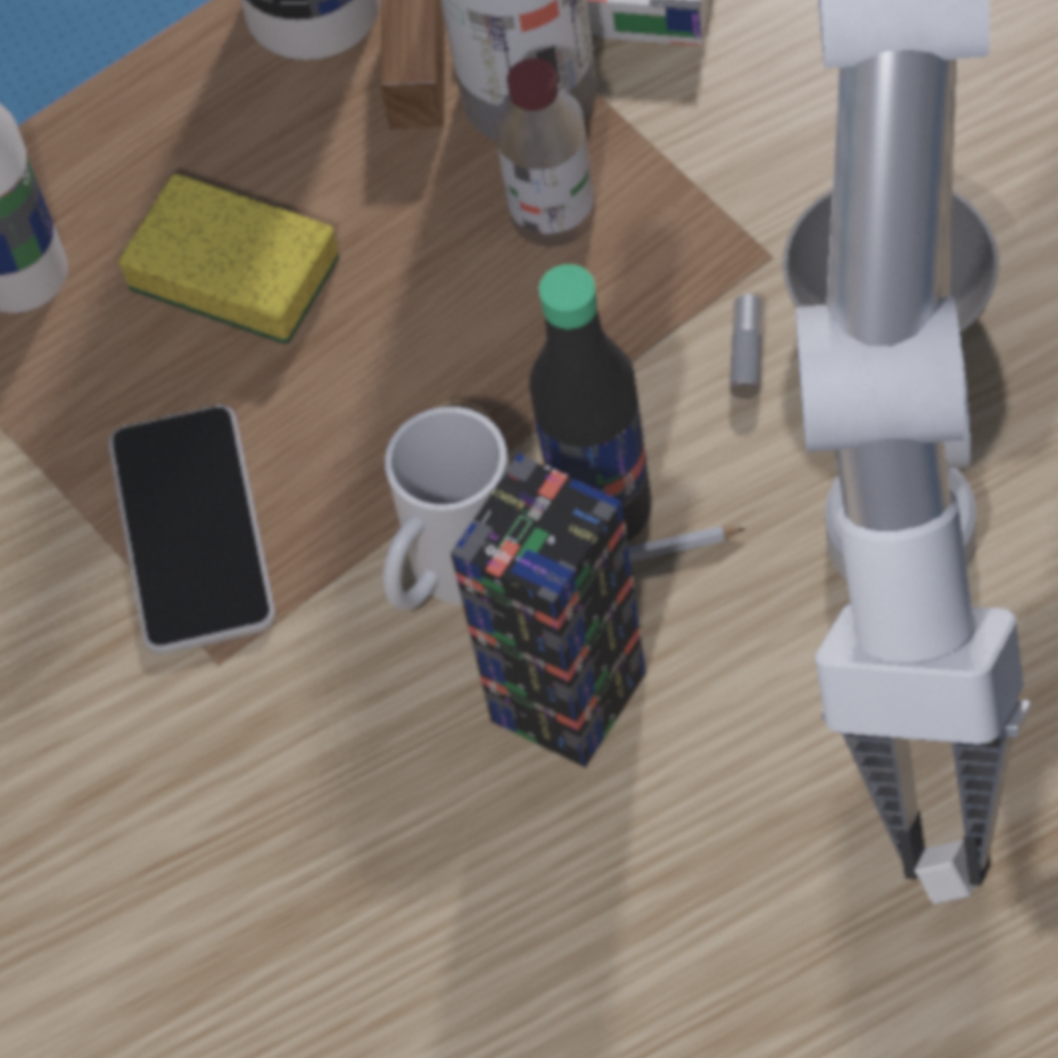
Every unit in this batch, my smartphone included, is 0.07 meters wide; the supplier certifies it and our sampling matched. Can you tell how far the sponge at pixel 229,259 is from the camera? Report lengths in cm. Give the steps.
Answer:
Real size ≈ 8.0 cm
Opposite edges: (208, 318), (249, 200)
Size in the image = √((249 − 208)² + (318 − 200)²) = 125 px
Focal length ≈ 3430 px
Distance = focal length × real size / size in the image = 3430 × 8.0 / 125 = 219.5 cm
